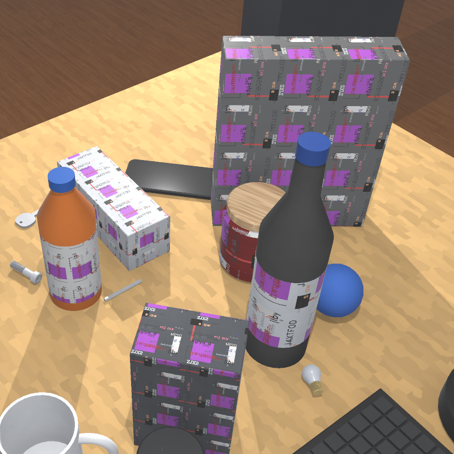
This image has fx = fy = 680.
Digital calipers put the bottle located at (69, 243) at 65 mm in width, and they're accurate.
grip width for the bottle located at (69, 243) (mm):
65
